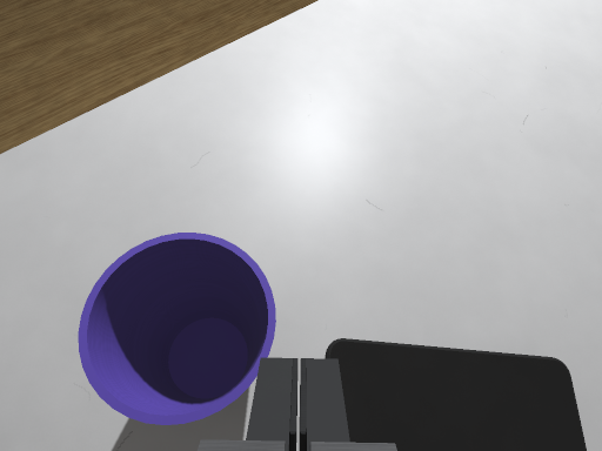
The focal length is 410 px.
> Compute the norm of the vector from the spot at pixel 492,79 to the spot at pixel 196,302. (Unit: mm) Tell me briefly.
Approximately 316mm.
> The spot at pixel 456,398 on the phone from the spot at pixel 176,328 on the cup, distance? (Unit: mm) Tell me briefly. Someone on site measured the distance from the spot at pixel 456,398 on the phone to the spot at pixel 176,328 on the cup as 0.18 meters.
180mm, going by the figure you gave.
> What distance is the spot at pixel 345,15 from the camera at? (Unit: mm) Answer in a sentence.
The camera is 422mm from the spot at pixel 345,15.
